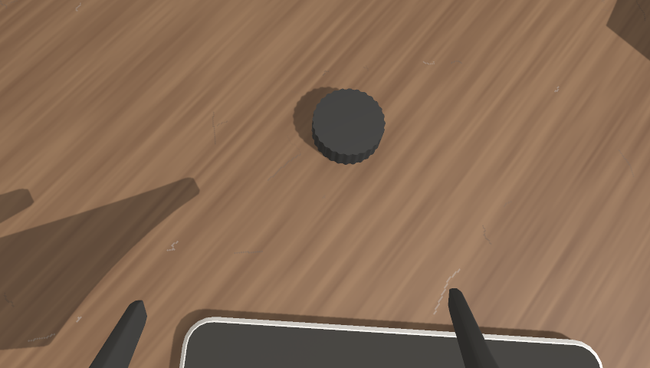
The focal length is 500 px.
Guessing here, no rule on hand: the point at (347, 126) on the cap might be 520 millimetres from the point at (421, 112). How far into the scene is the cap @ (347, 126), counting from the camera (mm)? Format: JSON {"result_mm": 212}
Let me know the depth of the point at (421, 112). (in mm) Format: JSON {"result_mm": 228}
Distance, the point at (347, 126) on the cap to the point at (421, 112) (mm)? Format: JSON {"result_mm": 39}
